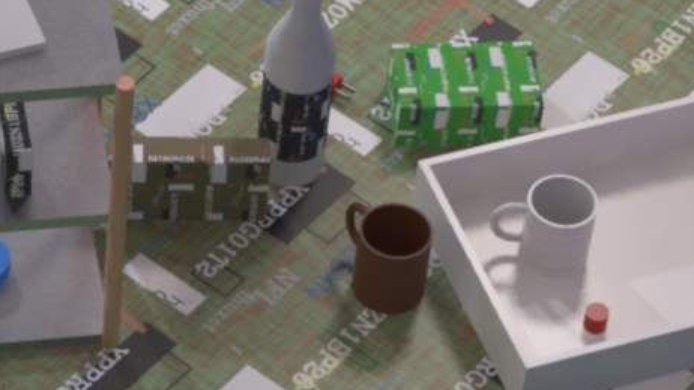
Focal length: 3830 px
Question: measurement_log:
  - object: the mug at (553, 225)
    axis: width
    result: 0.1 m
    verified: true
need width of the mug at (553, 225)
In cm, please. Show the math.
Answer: Physical size ≈ 10.0 cm, as given
There's nothing to calculate: the width is 10.0 cm.
